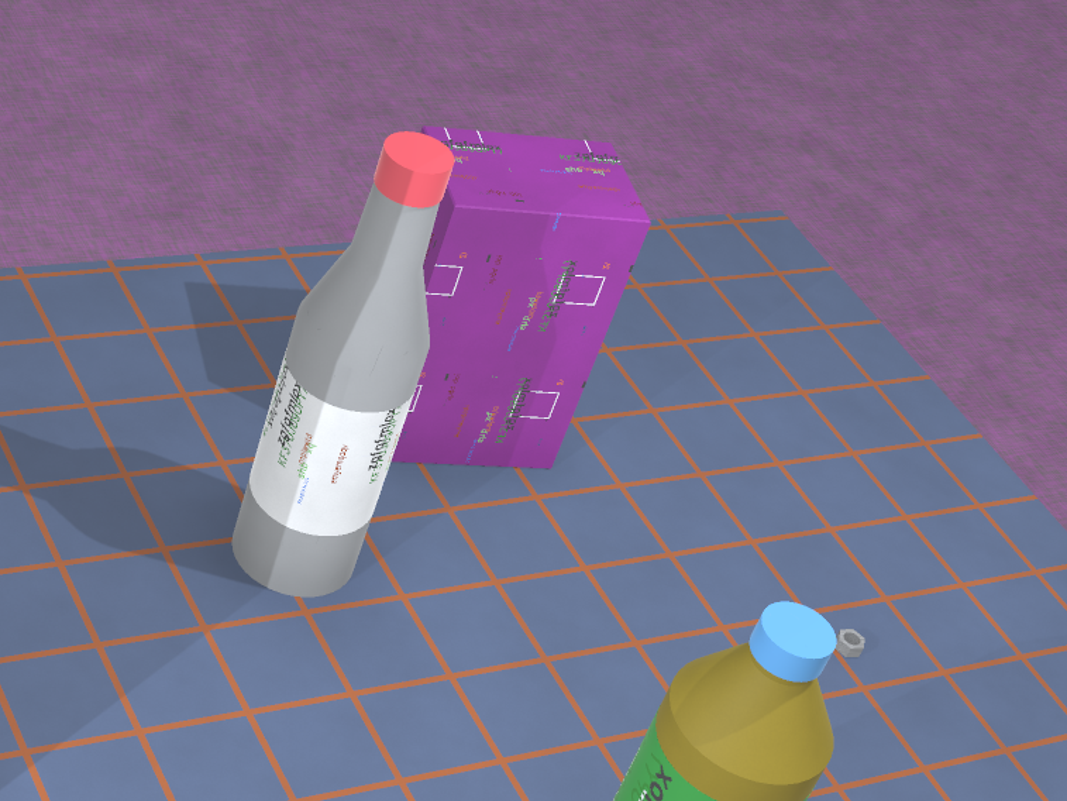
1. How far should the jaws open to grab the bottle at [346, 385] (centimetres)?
5.8 cm
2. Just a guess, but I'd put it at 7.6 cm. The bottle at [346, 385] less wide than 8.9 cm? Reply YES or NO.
YES
